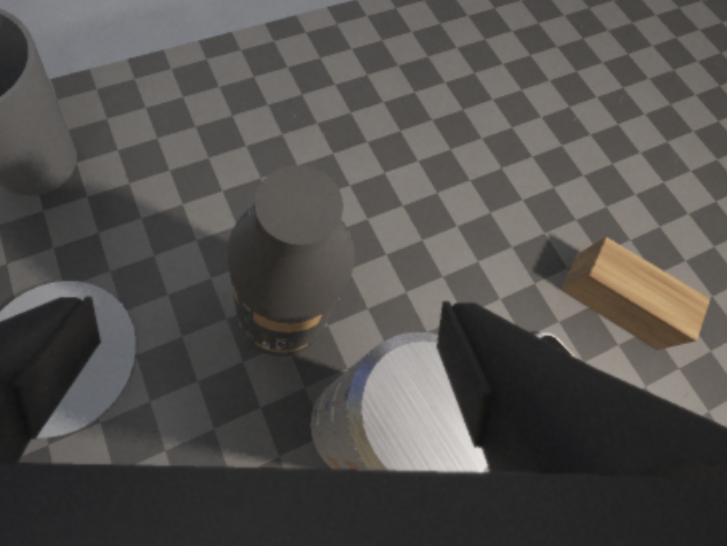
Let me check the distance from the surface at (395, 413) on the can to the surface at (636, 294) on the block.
approximately 21.8cm
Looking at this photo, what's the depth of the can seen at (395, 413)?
approximately 16.2cm
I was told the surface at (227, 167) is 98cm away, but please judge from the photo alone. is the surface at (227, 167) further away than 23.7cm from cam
yes
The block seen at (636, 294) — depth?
approximately 31.5cm
